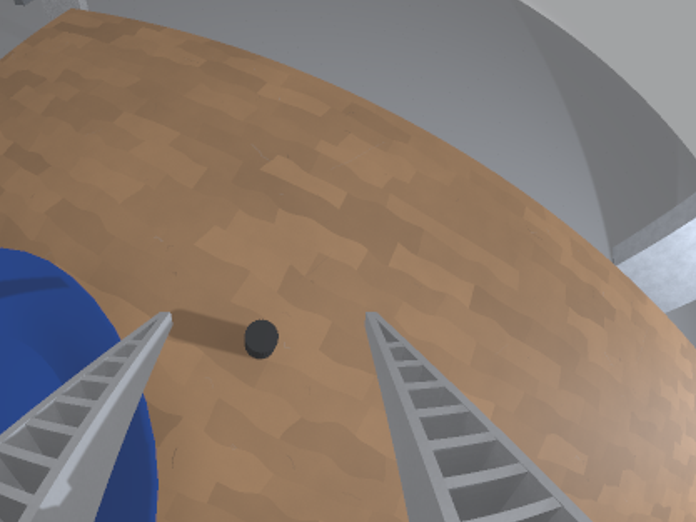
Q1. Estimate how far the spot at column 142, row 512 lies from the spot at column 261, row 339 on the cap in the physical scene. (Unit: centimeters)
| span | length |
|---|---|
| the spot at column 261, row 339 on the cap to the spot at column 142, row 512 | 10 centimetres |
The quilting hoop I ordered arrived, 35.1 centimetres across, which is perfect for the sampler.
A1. 10 centimetres.

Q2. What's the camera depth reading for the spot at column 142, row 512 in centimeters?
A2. 11 centimetres.

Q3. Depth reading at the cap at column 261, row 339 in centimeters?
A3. 15.9 centimetres.

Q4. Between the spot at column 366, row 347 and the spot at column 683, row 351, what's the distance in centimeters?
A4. 40.9 centimetres.

